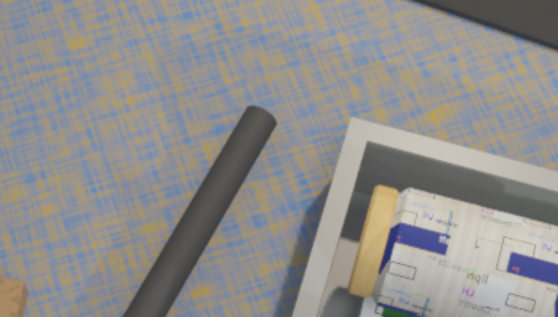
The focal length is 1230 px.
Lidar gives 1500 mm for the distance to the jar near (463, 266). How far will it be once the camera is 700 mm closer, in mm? 800 mm
